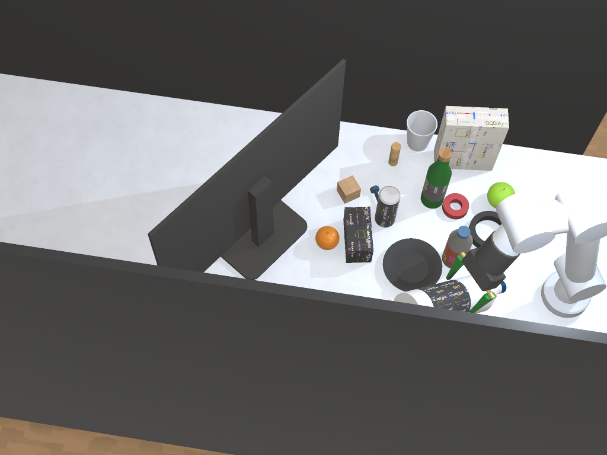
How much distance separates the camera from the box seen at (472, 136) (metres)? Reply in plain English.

The camera is separated from the box seen at (472, 136) by 2.32m.

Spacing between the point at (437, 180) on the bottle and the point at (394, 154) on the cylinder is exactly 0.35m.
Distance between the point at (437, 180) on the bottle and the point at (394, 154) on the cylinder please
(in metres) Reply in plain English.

Measured point to point, the point at (437, 180) on the bottle and the point at (394, 154) on the cylinder are 0.35m apart.

